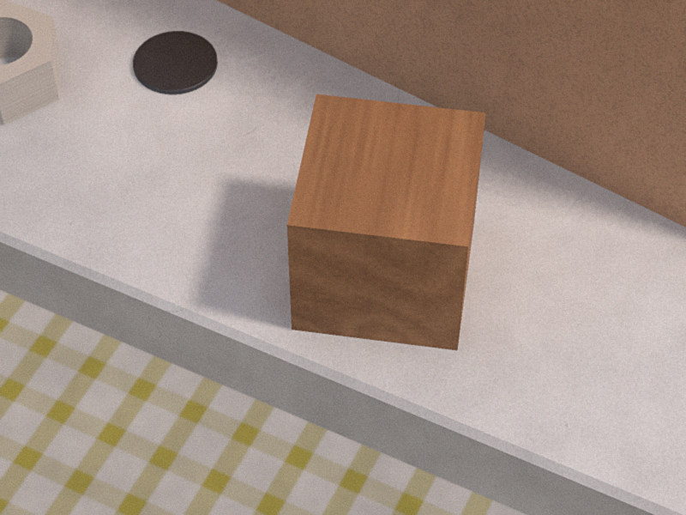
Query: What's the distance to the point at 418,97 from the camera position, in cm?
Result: 47 centimetres
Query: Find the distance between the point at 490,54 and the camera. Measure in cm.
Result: 44 centimetres
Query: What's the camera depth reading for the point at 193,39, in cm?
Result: 49 centimetres
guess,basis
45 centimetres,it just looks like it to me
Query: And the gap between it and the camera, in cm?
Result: 49 centimetres
